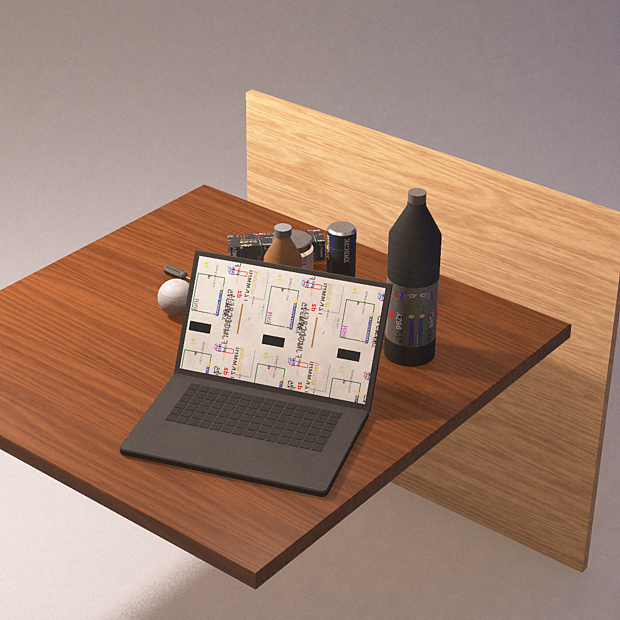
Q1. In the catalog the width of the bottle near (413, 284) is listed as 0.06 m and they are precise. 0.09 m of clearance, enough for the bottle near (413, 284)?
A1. yes

